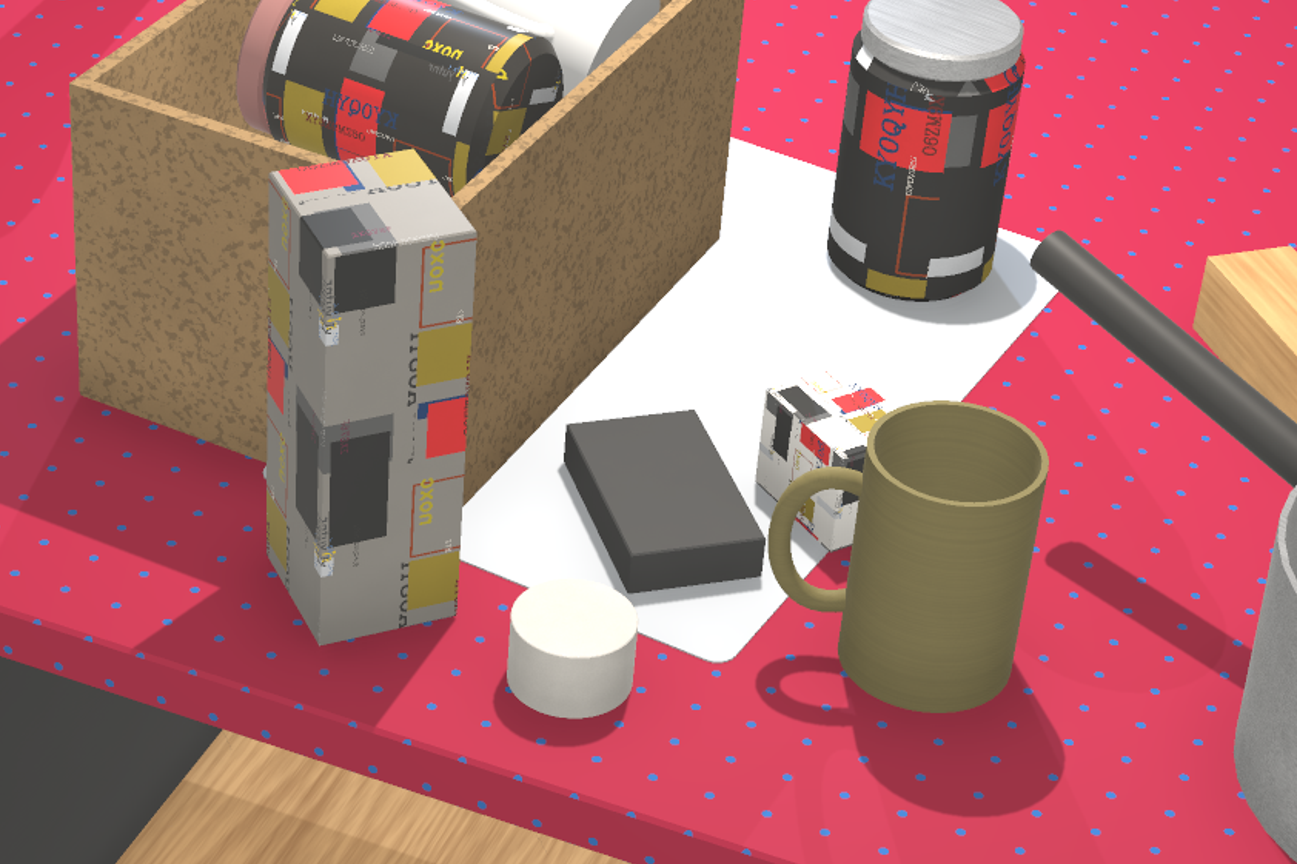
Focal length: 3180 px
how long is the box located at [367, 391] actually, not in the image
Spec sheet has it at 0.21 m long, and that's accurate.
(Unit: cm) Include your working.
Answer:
Real size ≈ 21.0 cm (your figure)
So the length is 21.0 cm.
